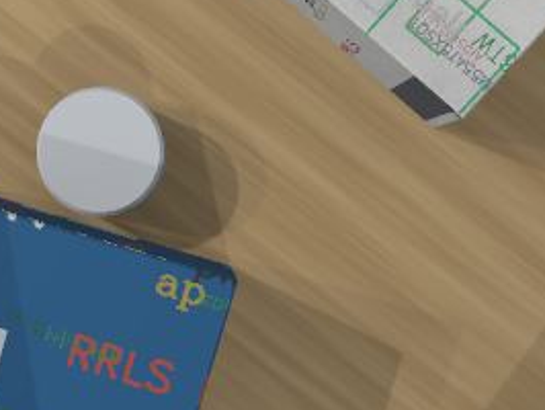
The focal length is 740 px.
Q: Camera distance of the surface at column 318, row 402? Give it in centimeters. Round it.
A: The surface at column 318, row 402 sits about 24 centimetres away.
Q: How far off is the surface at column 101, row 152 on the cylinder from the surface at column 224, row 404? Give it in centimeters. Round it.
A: That's roughly 9 centimetres.
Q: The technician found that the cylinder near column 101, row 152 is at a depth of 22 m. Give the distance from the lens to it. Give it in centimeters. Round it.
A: Roughly 22 centimetres. The 22 m figure must have the wrong number or unit.
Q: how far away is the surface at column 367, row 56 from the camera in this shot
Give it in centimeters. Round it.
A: Looks like 23 centimetres.
